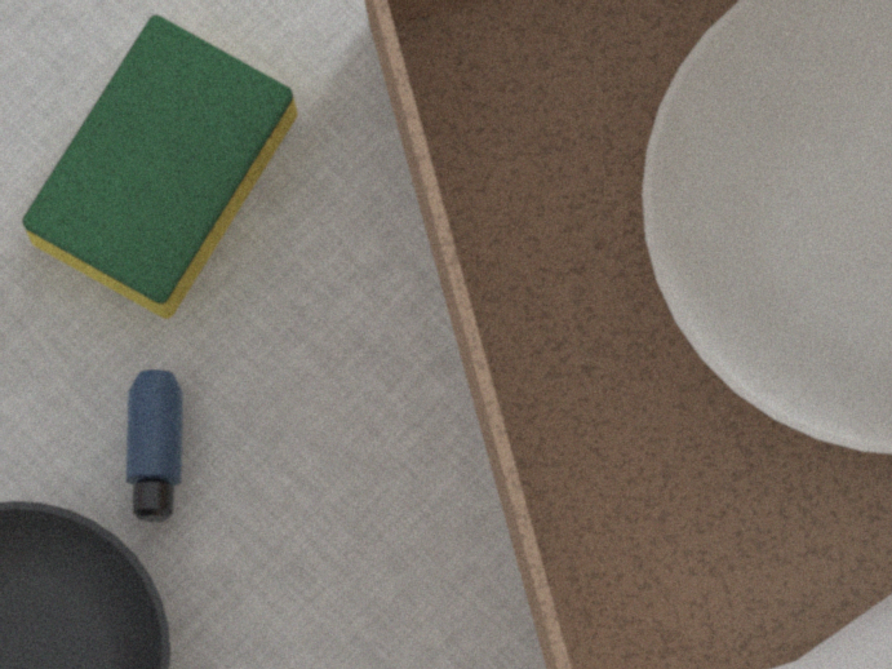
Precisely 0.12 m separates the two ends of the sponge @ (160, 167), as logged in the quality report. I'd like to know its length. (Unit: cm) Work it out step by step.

Real size ≈ 12.0 cm (given)
So the length is 12.0 cm.
